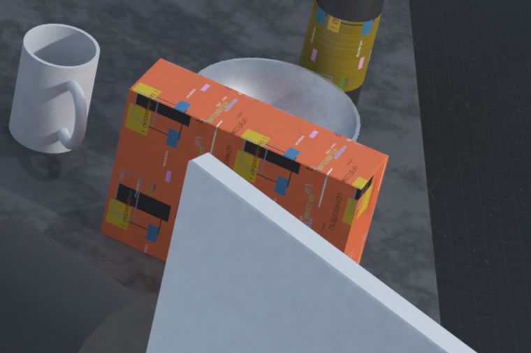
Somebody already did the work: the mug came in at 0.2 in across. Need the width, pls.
About 0.2 feet, going by the photo. Is 0.2 in a typo?
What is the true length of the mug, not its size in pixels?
0.4 feet
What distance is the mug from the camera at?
8.1 feet
